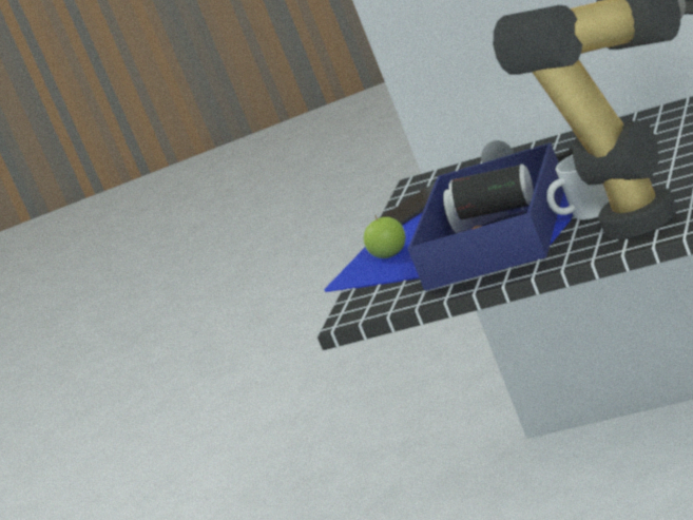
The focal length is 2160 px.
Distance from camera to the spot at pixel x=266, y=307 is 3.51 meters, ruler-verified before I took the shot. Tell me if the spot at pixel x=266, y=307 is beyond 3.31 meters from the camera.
yes
